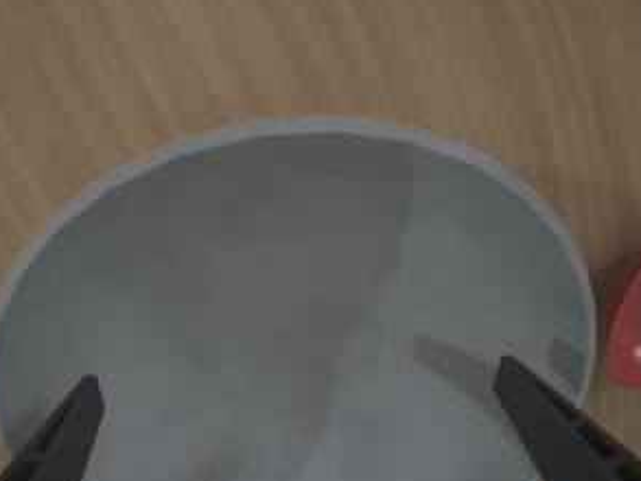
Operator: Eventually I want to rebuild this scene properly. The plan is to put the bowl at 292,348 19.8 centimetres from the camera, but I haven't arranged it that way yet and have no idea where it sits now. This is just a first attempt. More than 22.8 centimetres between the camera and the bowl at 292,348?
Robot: no
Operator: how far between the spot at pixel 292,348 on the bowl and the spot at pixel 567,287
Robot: Taking depth into account, the spot at pixel 292,348 on the bowl and the spot at pixel 567,287 are 9.1 centimetres apart.
